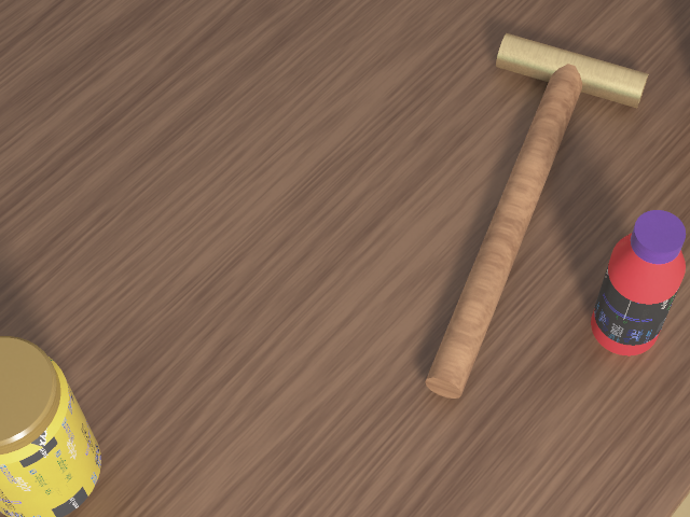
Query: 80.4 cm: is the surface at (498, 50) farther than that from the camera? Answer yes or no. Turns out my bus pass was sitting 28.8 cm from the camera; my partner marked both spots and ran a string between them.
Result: yes
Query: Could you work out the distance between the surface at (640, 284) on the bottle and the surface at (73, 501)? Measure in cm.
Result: The Euclidean distance from the surface at (640, 284) on the bottle to the surface at (73, 501) measures 36.9 cm.
